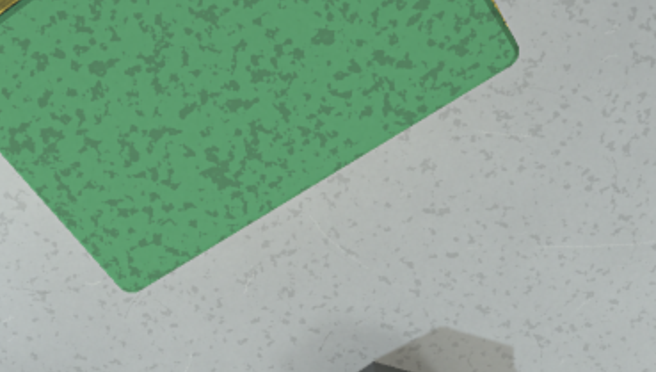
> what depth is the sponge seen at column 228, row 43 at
19.4 cm
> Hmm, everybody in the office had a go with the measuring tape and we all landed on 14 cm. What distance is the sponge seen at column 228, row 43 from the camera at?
14 cm
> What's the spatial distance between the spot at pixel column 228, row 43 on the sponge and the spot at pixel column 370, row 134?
2.3 cm
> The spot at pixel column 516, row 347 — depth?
19.4 cm
